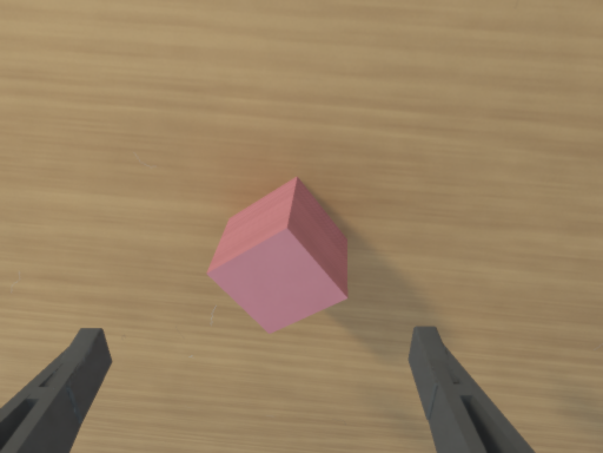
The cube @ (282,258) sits 134 mm from the camera.
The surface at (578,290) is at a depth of 173 mm.
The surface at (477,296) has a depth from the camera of 179 mm.
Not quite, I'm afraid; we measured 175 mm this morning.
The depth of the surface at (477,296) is 175 mm.
